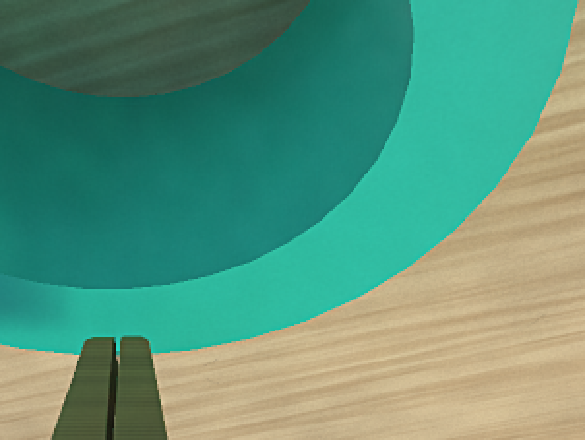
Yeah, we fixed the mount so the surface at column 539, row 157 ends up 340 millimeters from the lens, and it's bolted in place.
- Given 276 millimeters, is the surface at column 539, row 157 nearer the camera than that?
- no
